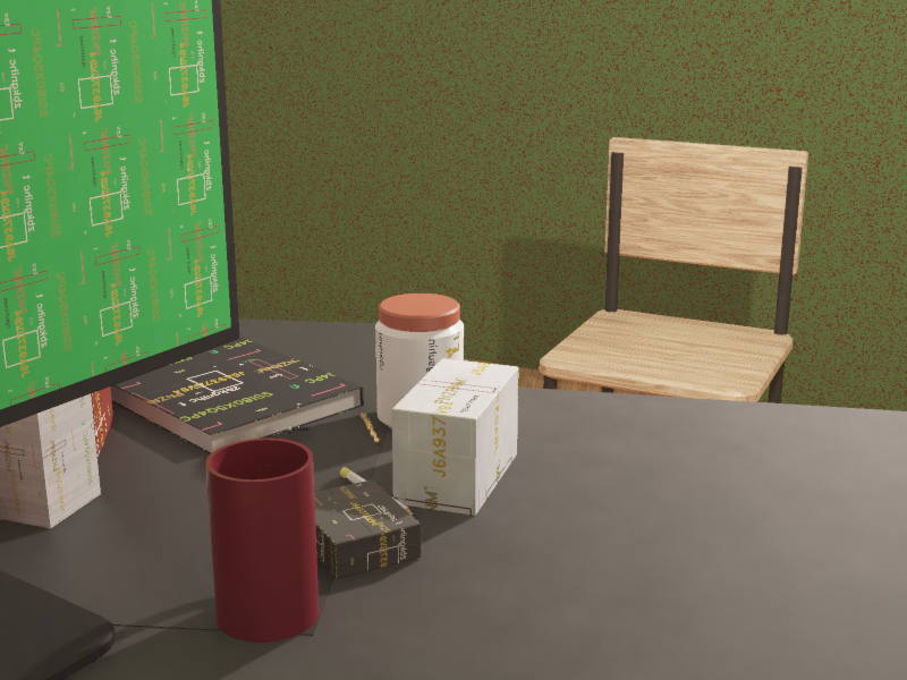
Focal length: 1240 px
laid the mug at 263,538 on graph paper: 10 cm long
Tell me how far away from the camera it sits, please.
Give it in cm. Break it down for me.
Physical size: about 10.0 cm (from the question)
Edge pixels: (257, 438), (271, 641)
Size in the image = sqrt((271 - 257)^2 + (641 - 438)^2) = 203 px
Distance = focal length * physical size / size in the image = 1240 * 10.0 / 203 = 61.1 cm
